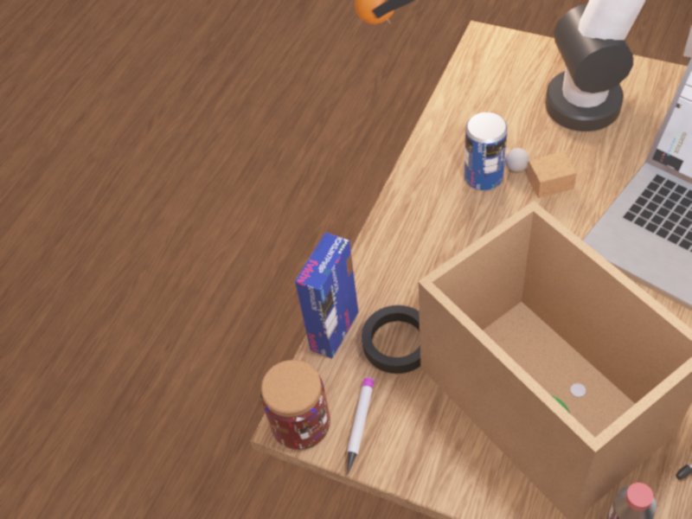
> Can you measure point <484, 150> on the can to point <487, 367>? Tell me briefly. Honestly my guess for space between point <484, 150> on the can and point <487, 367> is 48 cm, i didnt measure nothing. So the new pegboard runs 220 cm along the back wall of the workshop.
Close to 43.8 cm.
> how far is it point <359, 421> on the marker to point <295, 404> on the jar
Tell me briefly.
Just about 12.6 cm.
